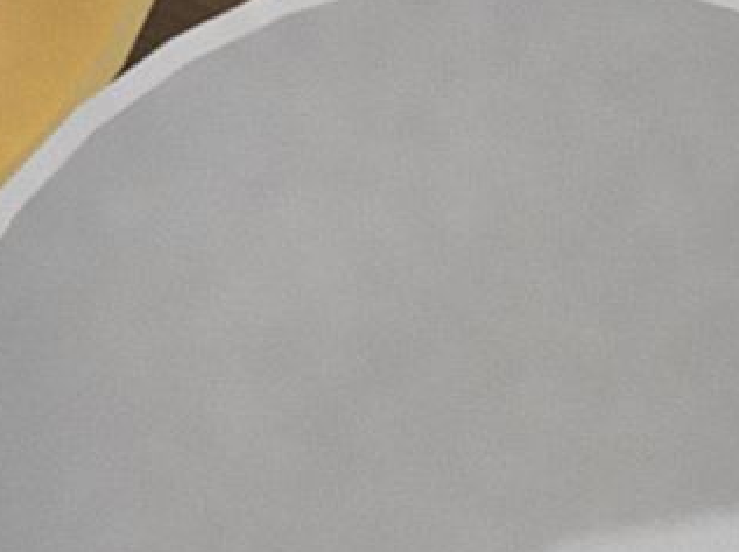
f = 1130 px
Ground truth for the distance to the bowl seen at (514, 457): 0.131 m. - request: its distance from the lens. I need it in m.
0.131 m

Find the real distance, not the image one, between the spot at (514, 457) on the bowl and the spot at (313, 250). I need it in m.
About 0.034 m

